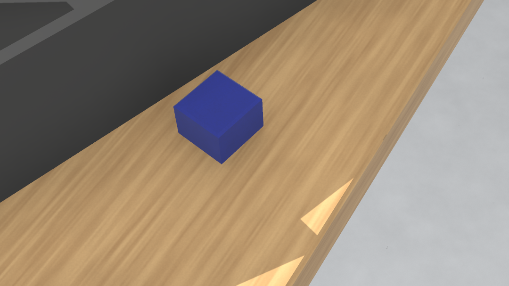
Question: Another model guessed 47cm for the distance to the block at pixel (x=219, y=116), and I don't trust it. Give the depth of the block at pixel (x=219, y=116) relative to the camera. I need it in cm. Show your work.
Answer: True span: about 3.7 cm
Edges: (190, 141), (247, 89)
Span in pixels = sqrt((247 - 190)^2 + (141 - 89)^2) = 77 px
Focal length: about 770 px
Distance from the camera = focal length * true span / span in pixels = 770 * 3.7 / 77 = 37.0 cm
